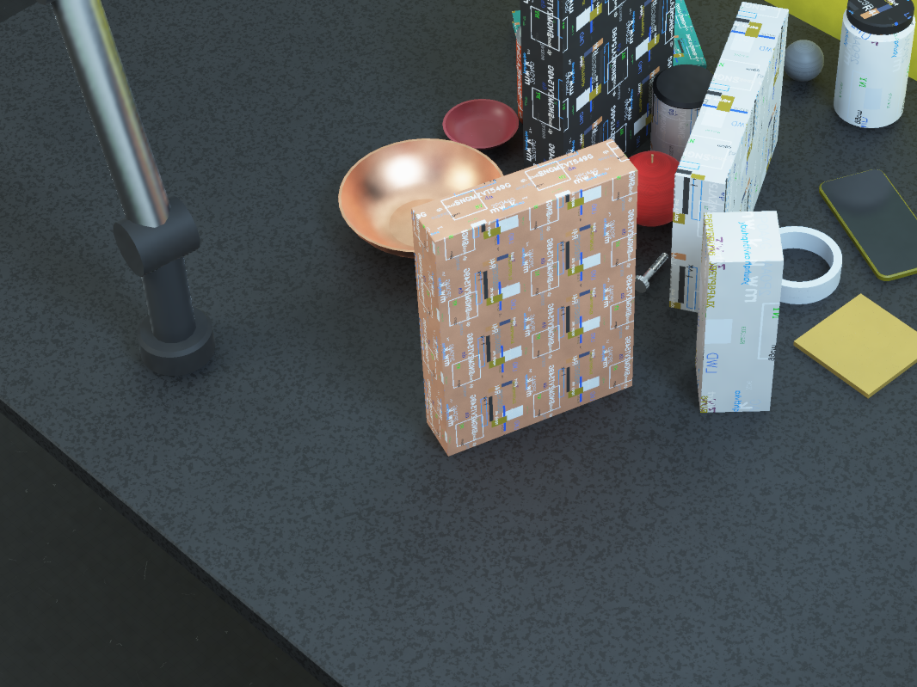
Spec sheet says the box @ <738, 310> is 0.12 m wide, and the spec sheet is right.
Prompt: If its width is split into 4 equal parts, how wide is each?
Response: 0.03 m.

